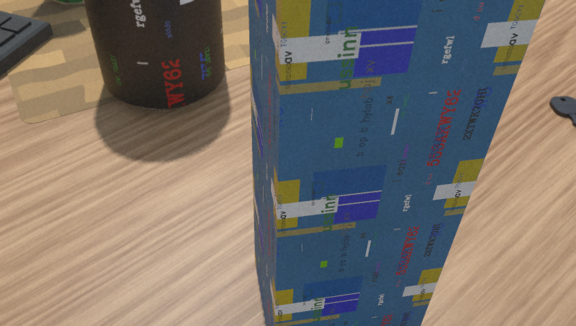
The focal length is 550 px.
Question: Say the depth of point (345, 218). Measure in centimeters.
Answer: 18.5

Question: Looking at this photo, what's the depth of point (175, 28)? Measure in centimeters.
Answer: 34.6

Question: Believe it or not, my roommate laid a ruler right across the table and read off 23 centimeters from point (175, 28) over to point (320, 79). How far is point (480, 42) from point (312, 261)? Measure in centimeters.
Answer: 9.7

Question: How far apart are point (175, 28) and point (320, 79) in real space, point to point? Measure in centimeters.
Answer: 23

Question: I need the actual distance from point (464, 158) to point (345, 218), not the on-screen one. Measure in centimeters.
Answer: 4.3

